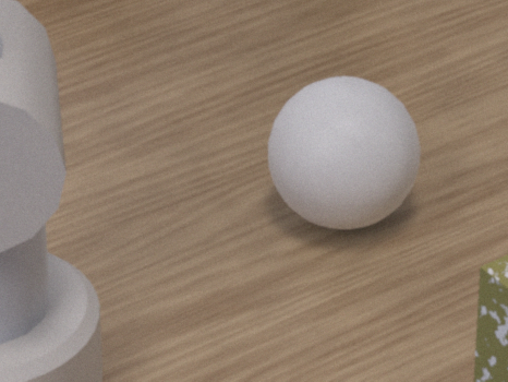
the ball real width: 2.2in
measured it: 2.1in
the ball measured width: 2.1in
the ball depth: 34.2in
